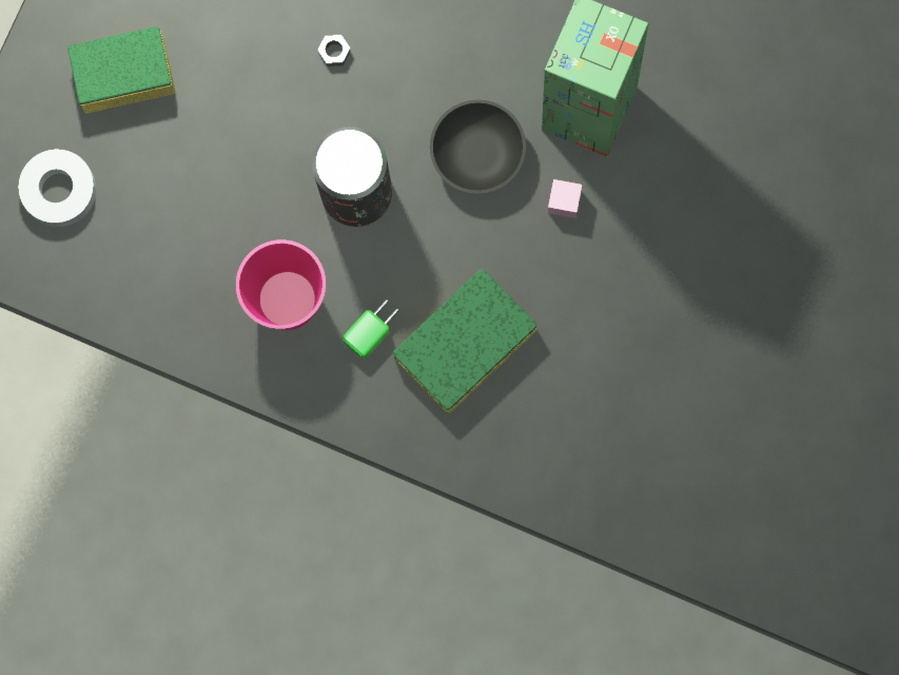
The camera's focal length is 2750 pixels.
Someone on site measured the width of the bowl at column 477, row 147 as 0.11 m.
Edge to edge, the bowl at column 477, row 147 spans 0.11 m.
